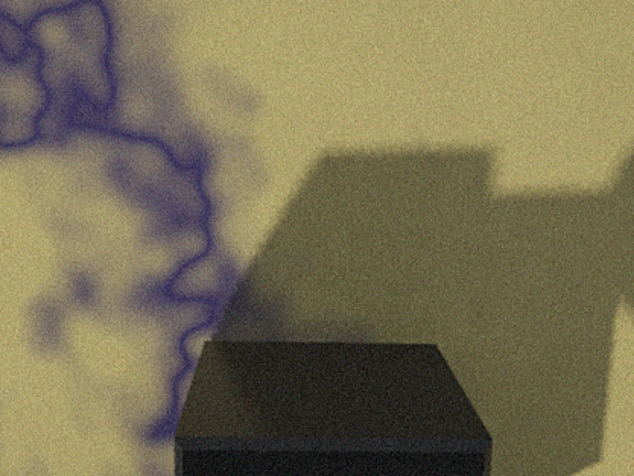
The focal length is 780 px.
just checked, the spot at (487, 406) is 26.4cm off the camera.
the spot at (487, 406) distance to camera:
26.4cm
